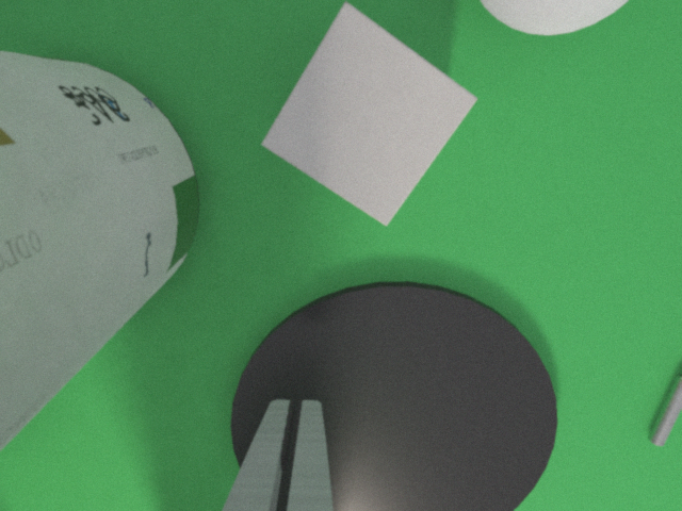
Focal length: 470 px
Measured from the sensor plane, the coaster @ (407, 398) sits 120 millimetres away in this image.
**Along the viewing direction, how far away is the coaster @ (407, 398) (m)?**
0.12 metres

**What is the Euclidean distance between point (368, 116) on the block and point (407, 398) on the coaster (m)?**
0.075 metres

